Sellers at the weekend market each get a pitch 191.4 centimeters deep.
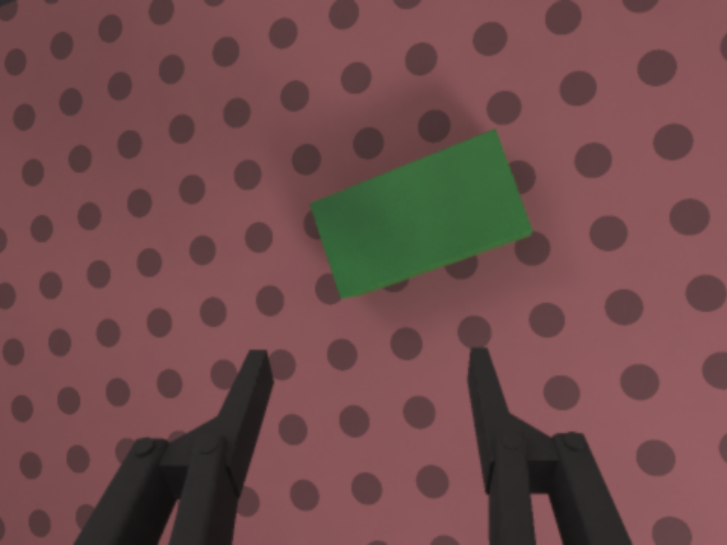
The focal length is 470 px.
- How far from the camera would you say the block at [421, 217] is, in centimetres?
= 18.5
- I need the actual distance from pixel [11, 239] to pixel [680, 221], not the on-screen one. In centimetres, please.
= 33.7
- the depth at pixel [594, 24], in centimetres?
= 18.8
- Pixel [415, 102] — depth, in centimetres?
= 21.2
